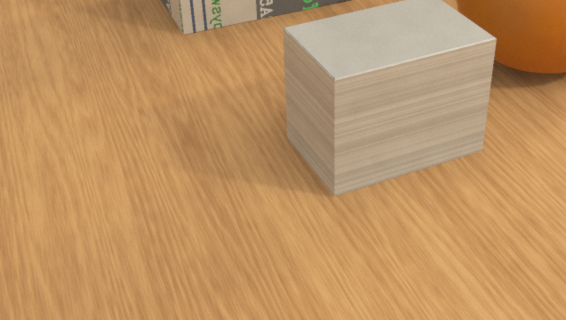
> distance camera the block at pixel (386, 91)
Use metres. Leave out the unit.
0.3
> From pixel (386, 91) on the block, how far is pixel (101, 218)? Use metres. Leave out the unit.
0.116
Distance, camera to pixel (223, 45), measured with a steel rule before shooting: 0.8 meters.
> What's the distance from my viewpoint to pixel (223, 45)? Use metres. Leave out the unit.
0.8
